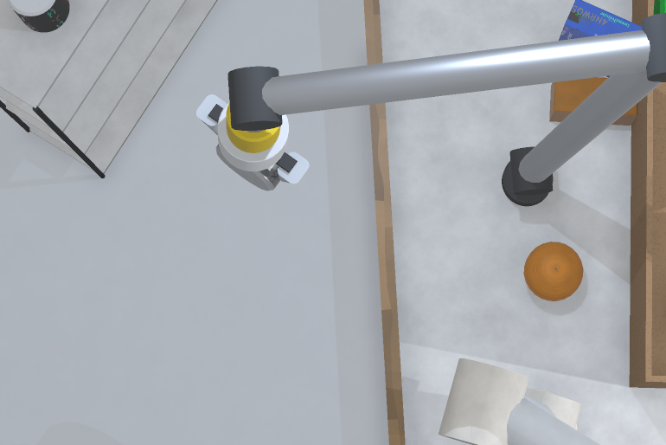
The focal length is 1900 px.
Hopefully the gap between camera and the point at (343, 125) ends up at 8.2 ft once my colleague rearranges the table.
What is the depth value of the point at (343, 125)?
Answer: roughly 11.2 ft
